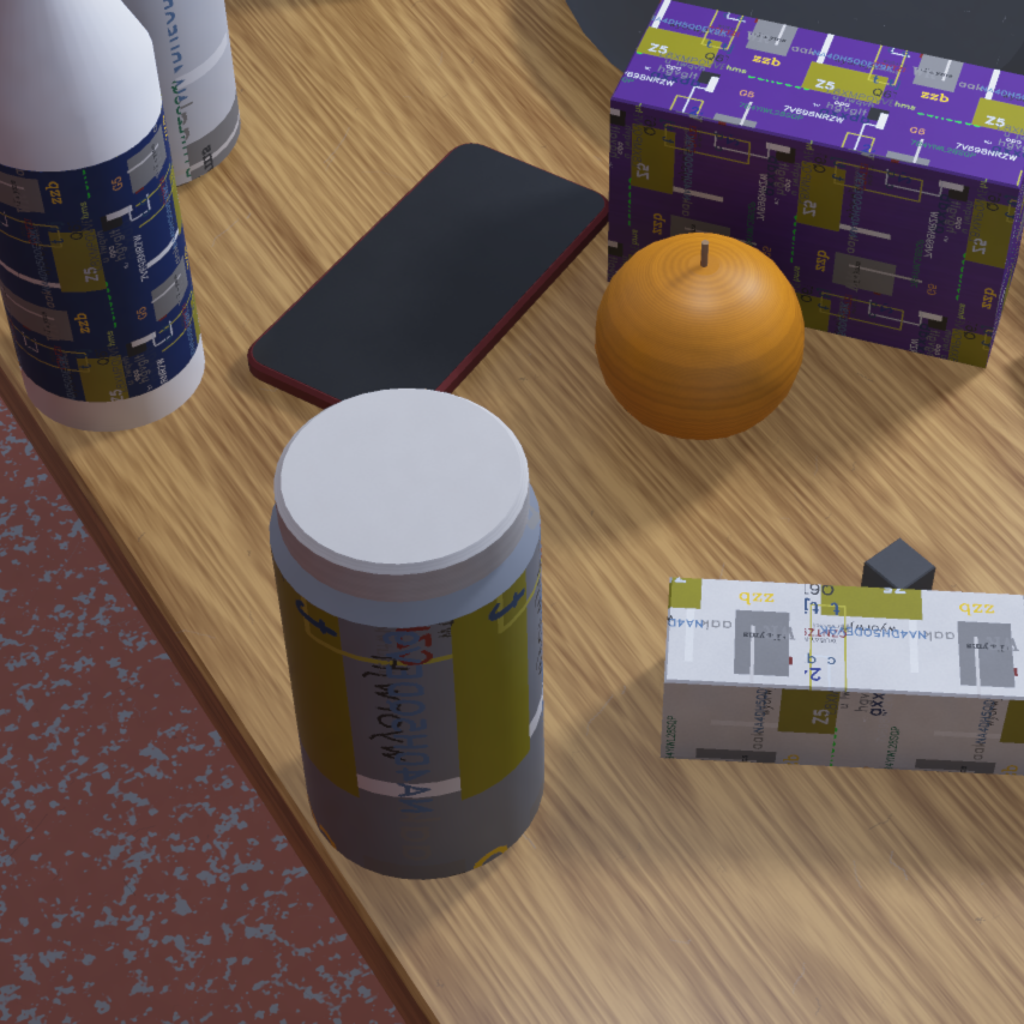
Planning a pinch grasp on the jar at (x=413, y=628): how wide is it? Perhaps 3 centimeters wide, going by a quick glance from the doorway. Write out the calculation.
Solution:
Depth ≈ 63.5 cm
Edge pixels: (284, 637), (541, 630)
Size in pixels = √((541 - 284)² + (637 - 630)²) = 257 px
Focal length ≈ 2310 px
Real size = depth × size in pixels / focal length = 63.5 × 257 / 2310 = 7.1 cm
